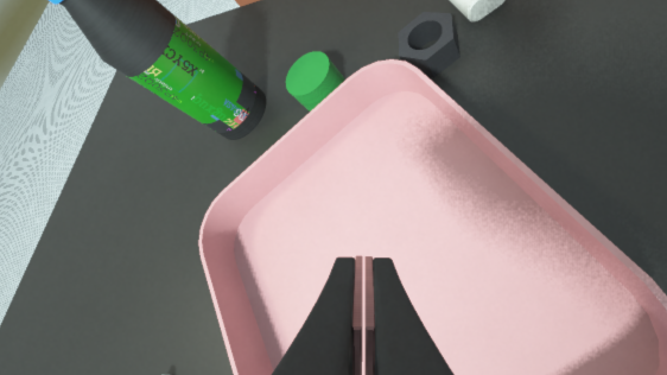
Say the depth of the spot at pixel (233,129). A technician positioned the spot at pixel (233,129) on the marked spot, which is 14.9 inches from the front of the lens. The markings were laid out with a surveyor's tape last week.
14.9 inches.
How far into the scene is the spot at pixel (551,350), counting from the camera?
7.6 inches.
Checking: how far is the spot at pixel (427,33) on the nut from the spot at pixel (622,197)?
7.4 inches.
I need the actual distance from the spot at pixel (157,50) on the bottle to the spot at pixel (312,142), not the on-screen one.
5.6 inches.
